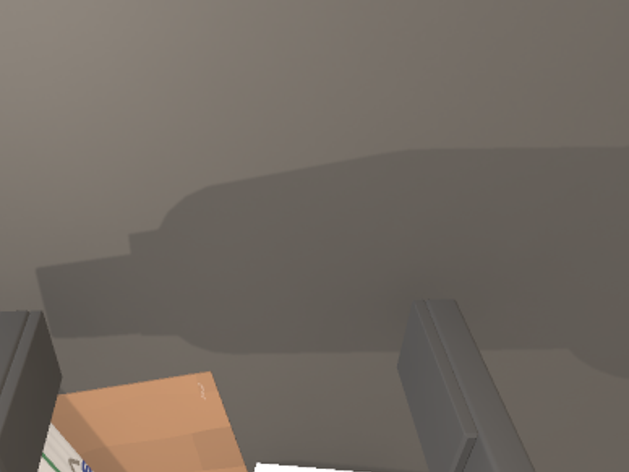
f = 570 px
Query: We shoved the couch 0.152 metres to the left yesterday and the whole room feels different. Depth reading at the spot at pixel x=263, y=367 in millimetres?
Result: Roughly 132 mm.
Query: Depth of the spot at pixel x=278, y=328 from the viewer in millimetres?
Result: 125 mm from the camera.
